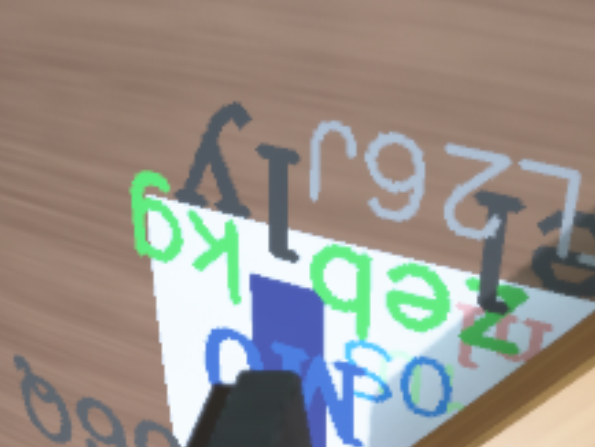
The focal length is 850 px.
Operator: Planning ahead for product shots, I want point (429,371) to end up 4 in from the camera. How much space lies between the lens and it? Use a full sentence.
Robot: Relative to the camera, point (429,371) sits at a depth of 7 in.
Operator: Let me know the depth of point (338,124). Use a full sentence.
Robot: Point (338,124) sits 7 in from the camera.
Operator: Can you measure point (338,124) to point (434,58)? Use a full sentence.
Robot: Measured in 3D, the distance from point (338,124) to point (434,58) is 1 in.
